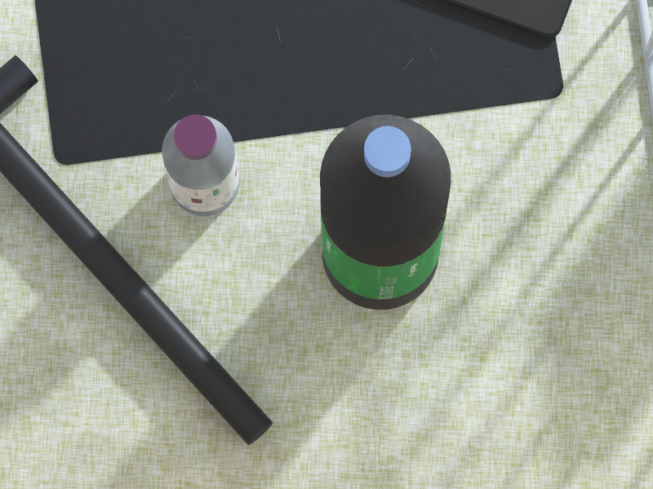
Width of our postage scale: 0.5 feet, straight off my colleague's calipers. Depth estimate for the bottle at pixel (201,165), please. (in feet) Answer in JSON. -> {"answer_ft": 6.4}
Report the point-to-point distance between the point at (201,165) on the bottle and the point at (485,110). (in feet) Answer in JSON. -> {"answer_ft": 0.8}
